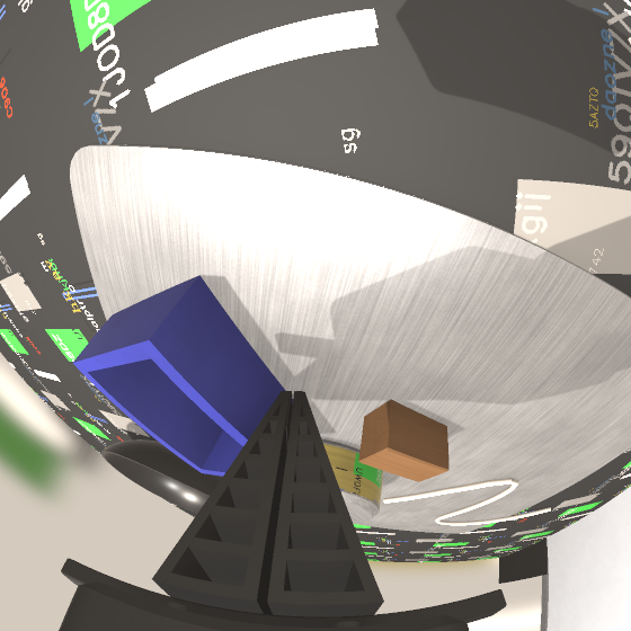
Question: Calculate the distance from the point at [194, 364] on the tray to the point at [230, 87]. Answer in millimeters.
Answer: 86mm

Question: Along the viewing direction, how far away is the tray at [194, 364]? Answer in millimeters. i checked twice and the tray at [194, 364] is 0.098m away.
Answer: 98mm

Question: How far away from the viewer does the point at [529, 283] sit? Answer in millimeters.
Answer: 84mm

